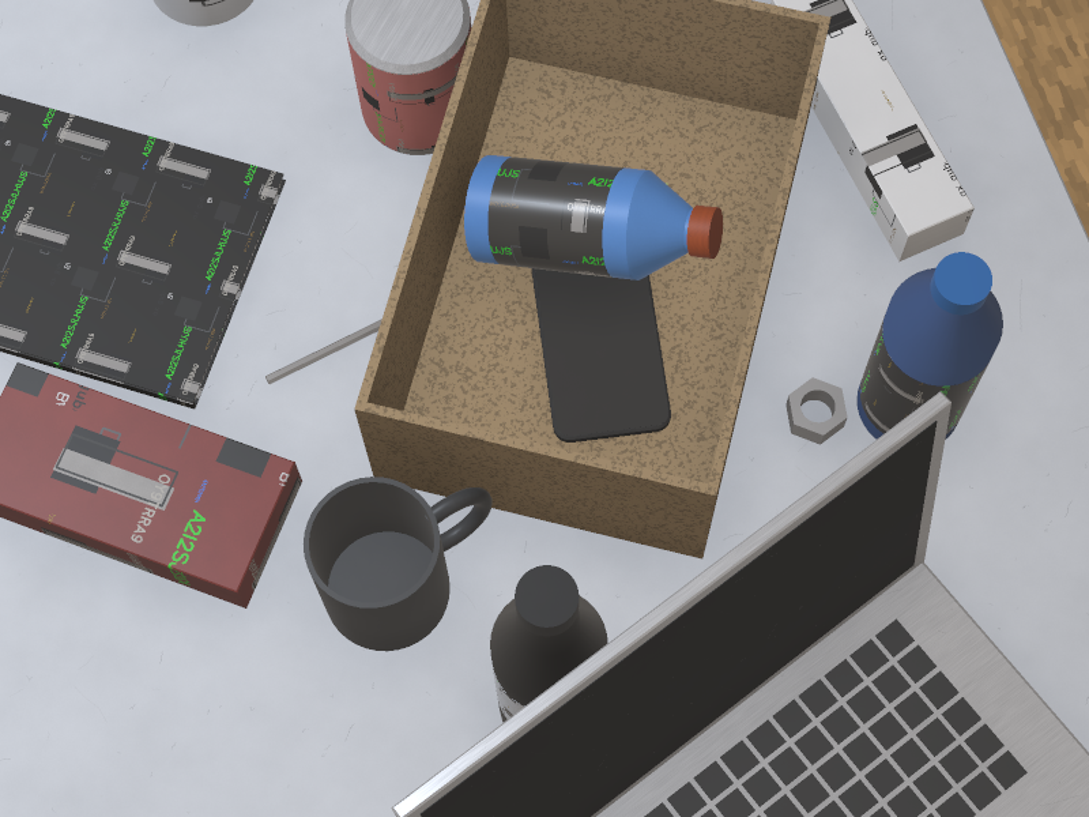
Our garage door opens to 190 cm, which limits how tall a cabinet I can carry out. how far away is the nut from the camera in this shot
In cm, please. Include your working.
Real size ≈ 3.7 cm
Edges: (787, 400), (845, 422)
Size in the image = √((845 - 787)² + (422 - 400)²) = 62 px
Focal length ≈ 2050 px
Distance from the camera = focal length × real size / size in the image = 2050 × 3.7 / 62 = 122.3 cm
